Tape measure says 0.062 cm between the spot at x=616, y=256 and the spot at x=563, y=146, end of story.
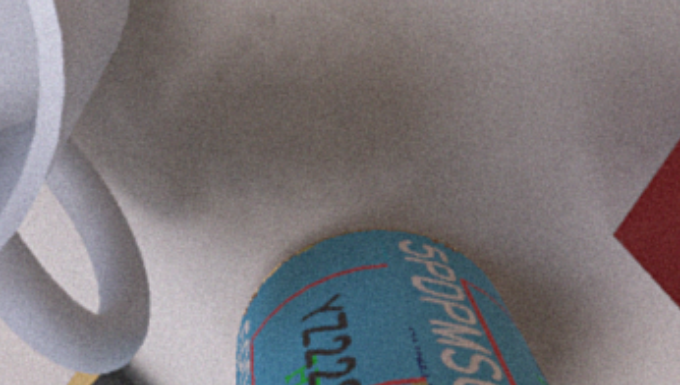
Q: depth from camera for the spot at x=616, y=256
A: around 22 cm
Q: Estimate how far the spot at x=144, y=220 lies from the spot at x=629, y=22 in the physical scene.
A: around 11.5 cm
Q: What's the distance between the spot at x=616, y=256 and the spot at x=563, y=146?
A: It looks closer to 3.2 cm, so I'd double-check that 0.062 cm.
